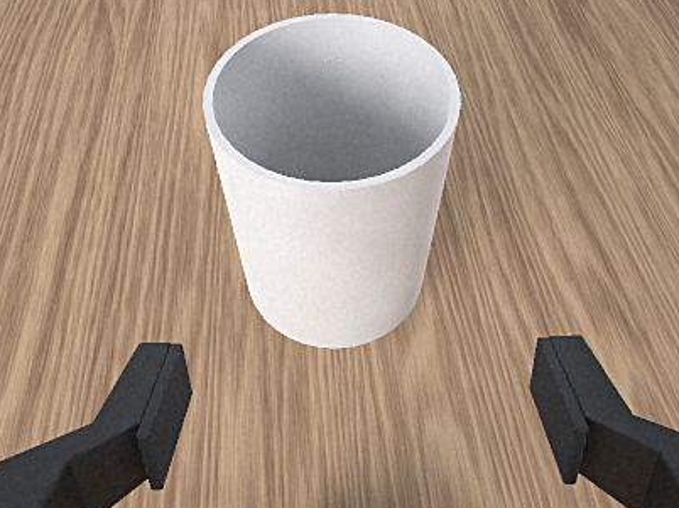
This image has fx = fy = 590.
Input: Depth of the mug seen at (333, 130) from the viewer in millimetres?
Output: Estimated at 268 millimeters.
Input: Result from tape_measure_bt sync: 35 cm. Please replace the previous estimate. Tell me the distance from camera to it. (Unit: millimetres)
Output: The camera is 350 millimeters from the mug seen at (333, 130).
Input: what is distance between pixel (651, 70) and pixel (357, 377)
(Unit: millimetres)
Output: Straight line: 364 millimeters.
